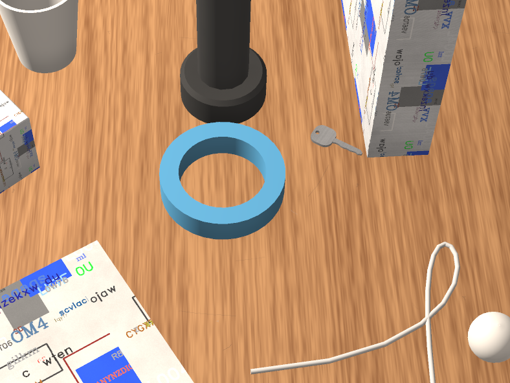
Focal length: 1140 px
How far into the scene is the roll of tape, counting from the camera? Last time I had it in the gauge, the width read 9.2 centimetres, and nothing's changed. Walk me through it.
Real size = 9.2 cm (as stated)
Edges: (160, 180), (285, 180)
Size in pixels = 285 − 160 = 125 px
Depth = focal length × real size / size in pixels = 1140 × 9.2 / 125 = 83.9 cm
